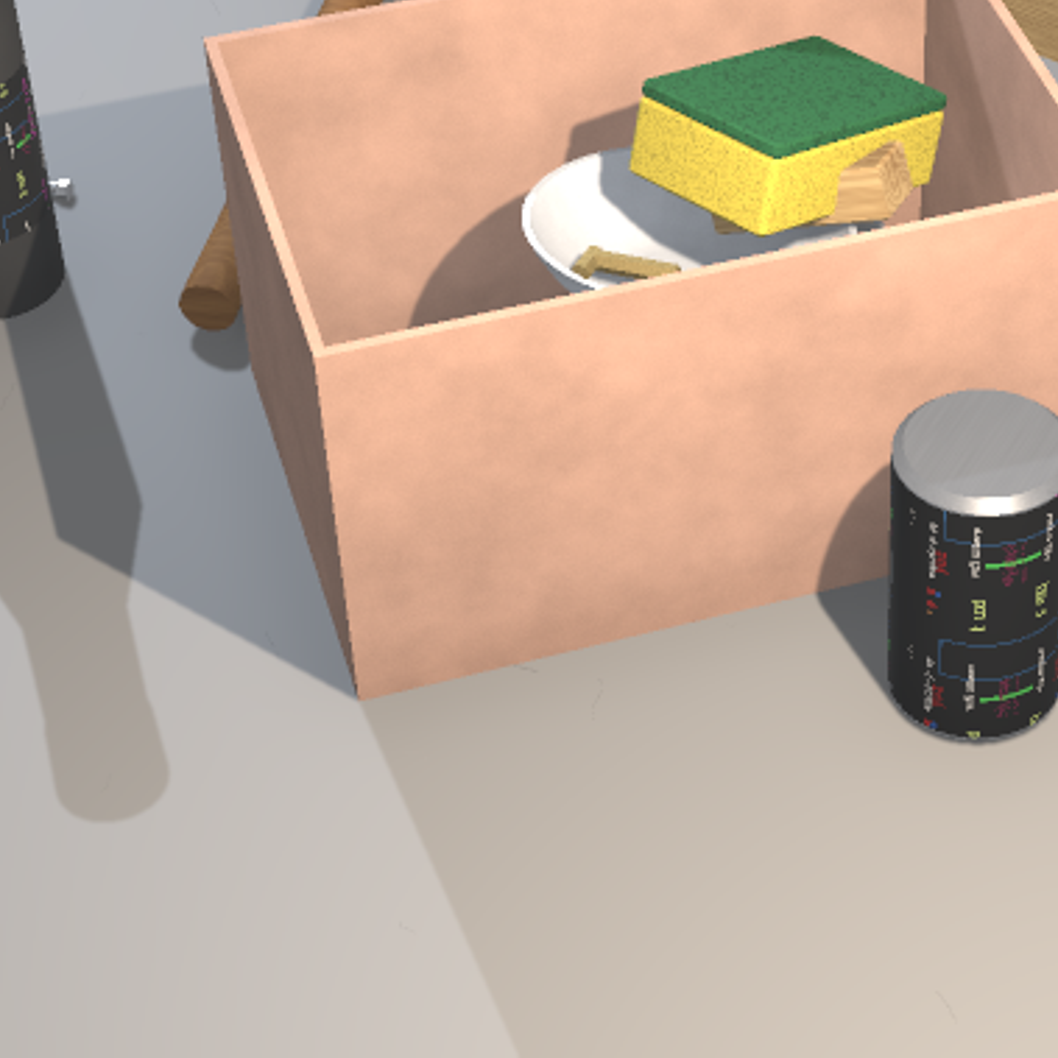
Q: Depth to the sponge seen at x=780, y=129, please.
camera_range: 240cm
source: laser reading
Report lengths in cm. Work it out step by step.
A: Distance ≈ 240.0 cm, as given
There's nothing to calculate: the depth is 240.0 cm.
